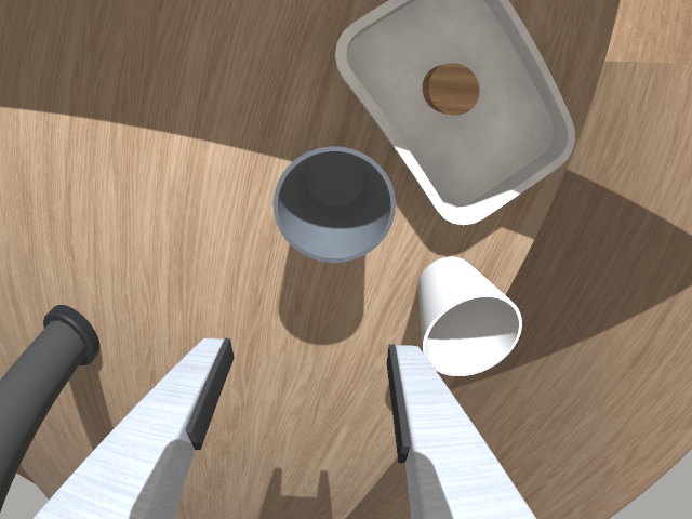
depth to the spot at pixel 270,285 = 34 cm
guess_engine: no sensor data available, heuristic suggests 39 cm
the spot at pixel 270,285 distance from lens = 34 cm
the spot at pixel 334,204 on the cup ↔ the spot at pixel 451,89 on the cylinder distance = 14 cm
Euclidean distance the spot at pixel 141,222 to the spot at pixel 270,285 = 15 cm
